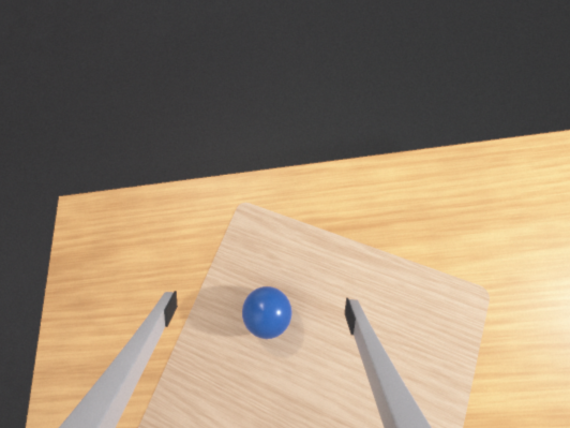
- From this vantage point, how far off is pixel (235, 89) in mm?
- about 1318 millimeters
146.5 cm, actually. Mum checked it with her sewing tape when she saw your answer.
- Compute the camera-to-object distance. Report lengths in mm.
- 1465 millimeters
